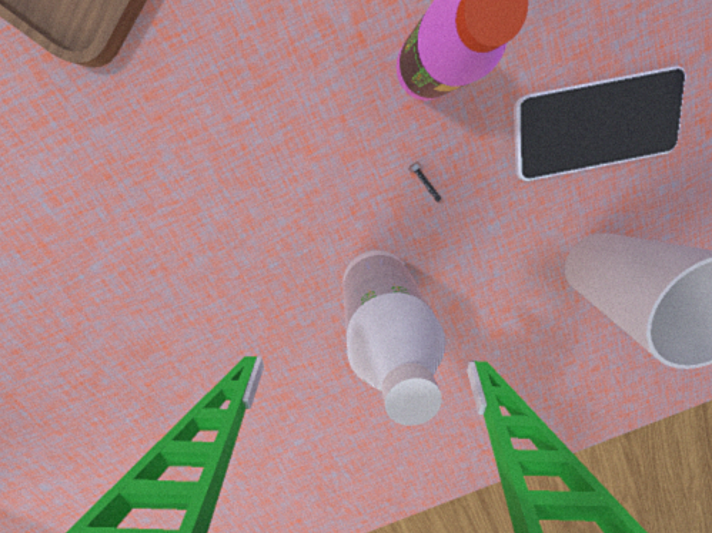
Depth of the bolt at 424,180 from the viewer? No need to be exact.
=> 31 cm.
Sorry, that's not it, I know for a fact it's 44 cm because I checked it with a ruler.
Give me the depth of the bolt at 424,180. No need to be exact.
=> No need to estimate: it's 44 cm.
